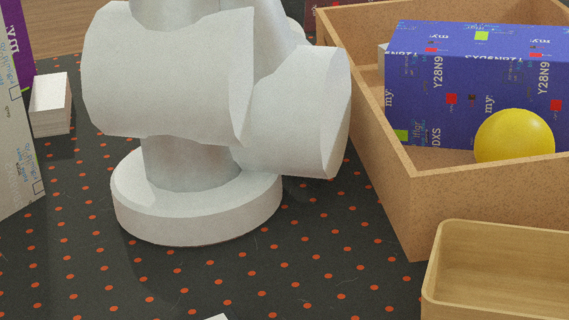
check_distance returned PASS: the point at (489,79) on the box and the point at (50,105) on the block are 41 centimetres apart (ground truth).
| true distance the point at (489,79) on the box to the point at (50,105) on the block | 41 centimetres |
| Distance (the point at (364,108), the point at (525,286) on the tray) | 20 centimetres |
